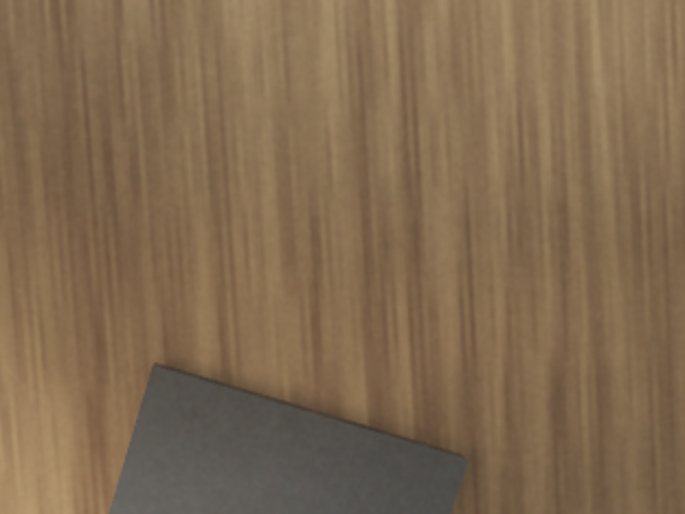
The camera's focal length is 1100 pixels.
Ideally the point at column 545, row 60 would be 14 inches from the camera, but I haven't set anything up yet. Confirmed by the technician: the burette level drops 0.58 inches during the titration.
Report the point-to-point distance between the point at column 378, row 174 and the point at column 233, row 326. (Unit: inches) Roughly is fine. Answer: 2 inches
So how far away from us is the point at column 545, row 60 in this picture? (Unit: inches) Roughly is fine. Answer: 10 inches
